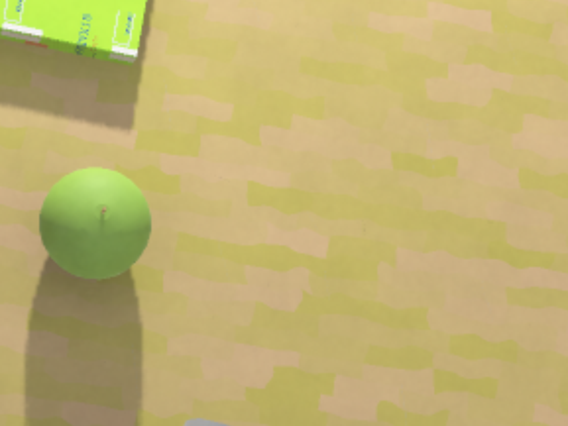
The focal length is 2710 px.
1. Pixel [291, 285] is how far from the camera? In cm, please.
~202cm
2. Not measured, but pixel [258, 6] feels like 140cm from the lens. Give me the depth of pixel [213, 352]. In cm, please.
~200cm
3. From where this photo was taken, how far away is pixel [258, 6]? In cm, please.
~207cm
